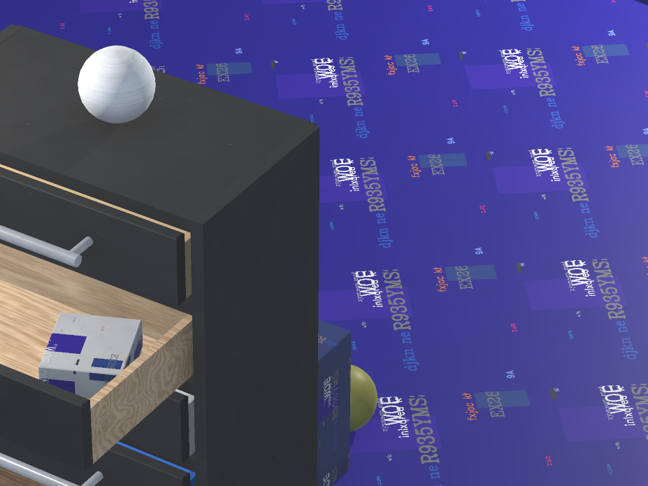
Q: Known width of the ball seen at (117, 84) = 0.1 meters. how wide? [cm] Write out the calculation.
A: Real size = 10.0 cm (given)
So the width is 10.0 cm.
